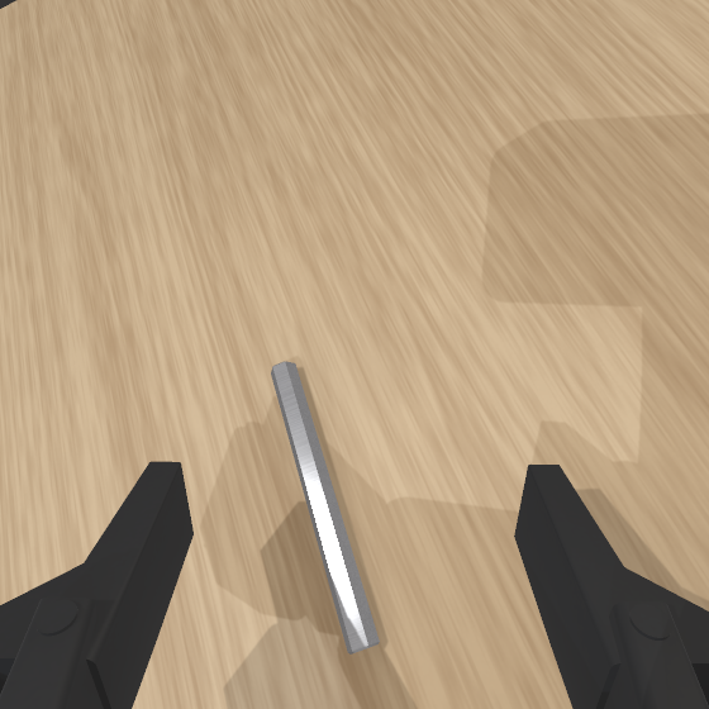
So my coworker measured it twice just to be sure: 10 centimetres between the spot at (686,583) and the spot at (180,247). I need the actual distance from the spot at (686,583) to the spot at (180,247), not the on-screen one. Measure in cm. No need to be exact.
I'll go with the given 10 centimetres.
